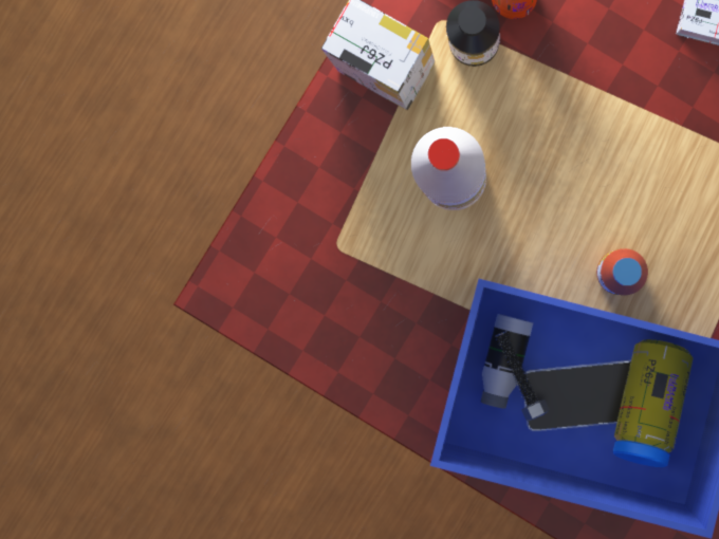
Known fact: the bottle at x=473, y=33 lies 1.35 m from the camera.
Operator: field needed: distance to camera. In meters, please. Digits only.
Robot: 1.35
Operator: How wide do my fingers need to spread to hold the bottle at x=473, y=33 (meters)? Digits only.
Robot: 0.05
